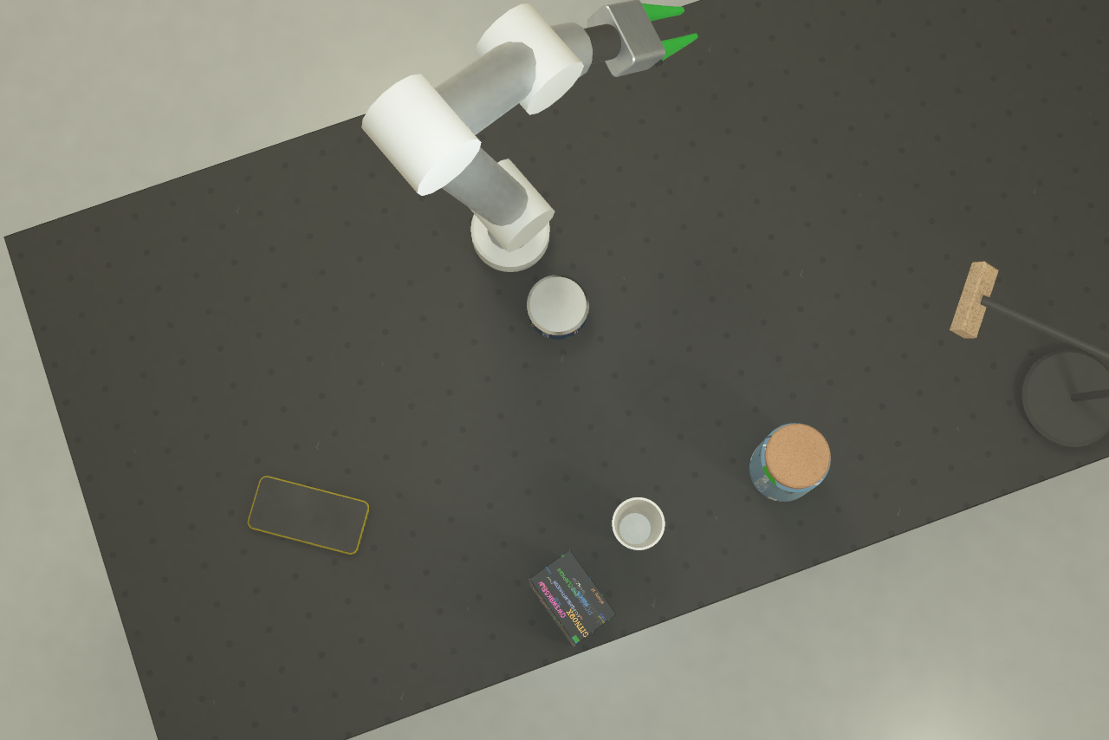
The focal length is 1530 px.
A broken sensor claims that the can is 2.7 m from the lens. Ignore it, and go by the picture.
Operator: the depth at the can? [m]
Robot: 2.08 m
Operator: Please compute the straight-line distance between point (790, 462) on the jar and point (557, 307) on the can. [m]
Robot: 0.38 m
